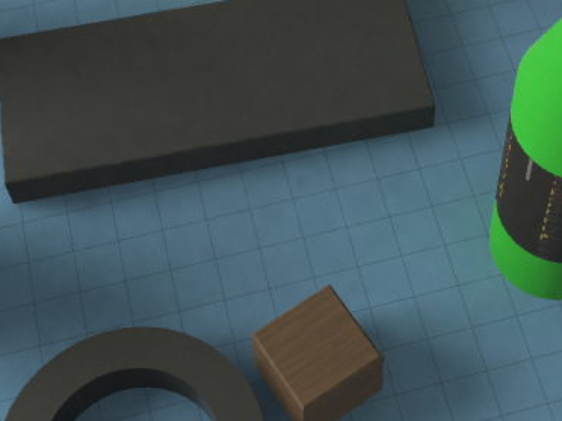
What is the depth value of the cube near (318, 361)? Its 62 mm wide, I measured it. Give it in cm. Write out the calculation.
Actual size = 6.2 cm (your figure)
Endpoints: (272, 391), (363, 331)
Apparent size = sqrt((363 - 272)^2 + (391 - 331)^2) = 109 px
Focal length ≈ 1360 px
Distance from the camera = focal length * actual size / apparent size = 1360 * 6.2 / 109 = 77.4 cm
